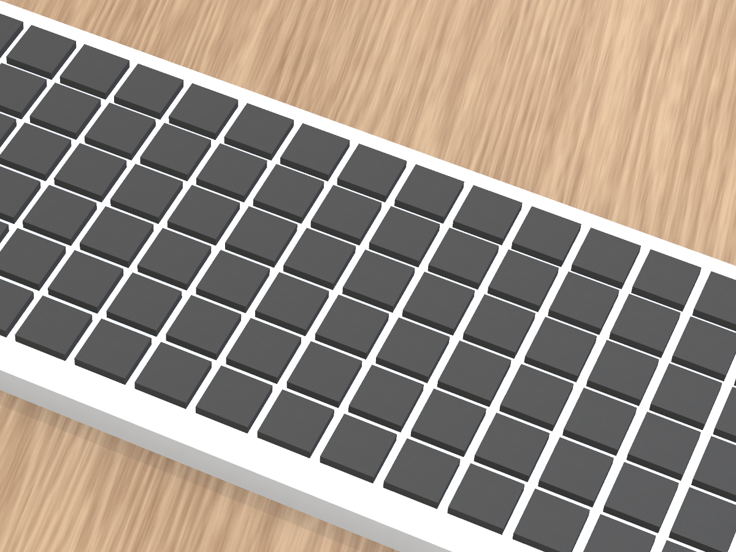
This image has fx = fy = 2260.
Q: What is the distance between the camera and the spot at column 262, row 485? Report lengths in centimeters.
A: About 62.4 centimetres
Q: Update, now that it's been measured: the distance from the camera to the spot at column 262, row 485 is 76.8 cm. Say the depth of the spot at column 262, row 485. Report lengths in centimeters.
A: 76.8 centimetres
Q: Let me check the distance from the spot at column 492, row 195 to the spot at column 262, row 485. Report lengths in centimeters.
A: About 14.9 centimetres
